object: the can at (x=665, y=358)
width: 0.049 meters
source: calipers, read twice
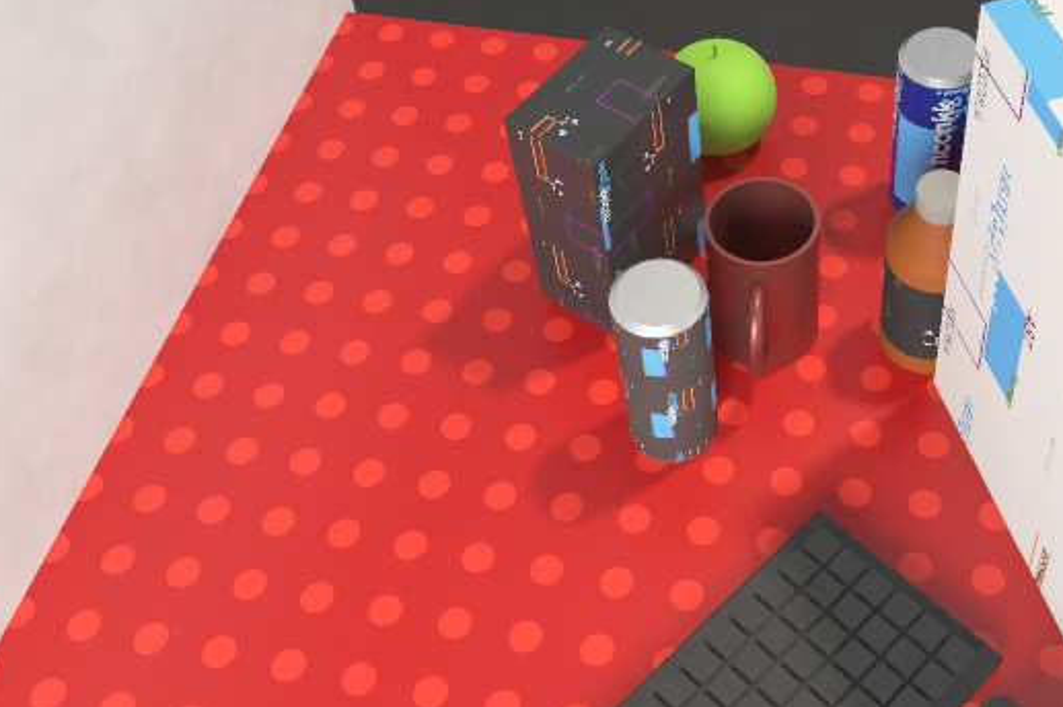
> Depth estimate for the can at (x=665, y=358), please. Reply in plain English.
Along the camera's viewing axis, the can at (x=665, y=358) is 0.767 meters out.
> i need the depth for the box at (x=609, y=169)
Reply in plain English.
In camera coordinates, the box at (x=609, y=169) has a depth of 0.8 meters.
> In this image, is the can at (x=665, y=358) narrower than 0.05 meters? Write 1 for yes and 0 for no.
1
